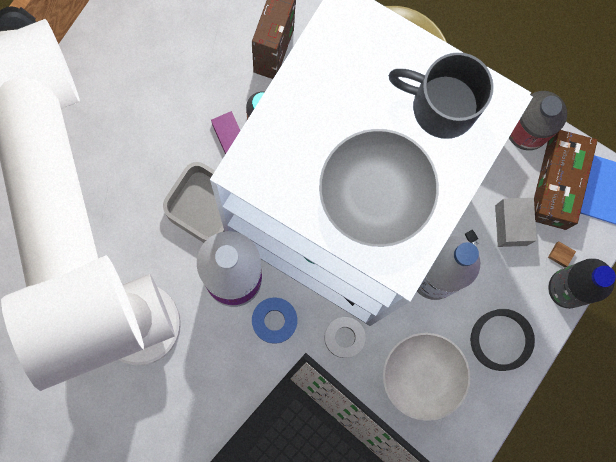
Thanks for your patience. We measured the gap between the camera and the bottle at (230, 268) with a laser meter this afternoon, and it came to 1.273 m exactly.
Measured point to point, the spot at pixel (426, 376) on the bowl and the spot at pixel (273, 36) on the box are 0.477 m apart.
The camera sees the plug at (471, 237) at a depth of 1.531 m.
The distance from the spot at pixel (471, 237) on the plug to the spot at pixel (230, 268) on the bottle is 0.397 m.
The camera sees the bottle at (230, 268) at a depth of 1.273 m.
